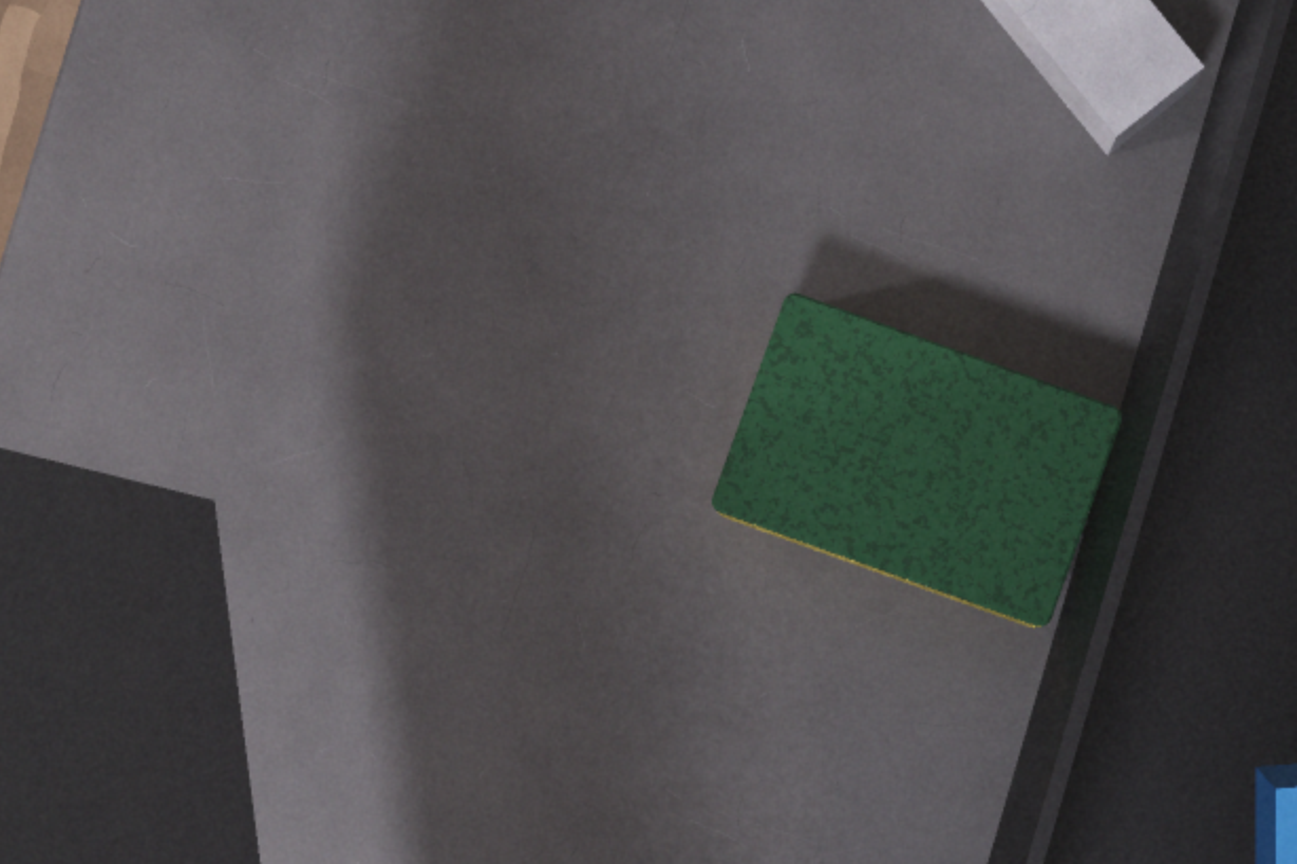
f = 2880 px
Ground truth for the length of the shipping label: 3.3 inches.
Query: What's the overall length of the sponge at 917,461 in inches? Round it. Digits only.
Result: 4
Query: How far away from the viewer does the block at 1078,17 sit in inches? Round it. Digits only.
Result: 36
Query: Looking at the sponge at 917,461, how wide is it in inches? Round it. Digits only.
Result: 3
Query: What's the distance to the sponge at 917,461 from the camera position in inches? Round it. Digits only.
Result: 35
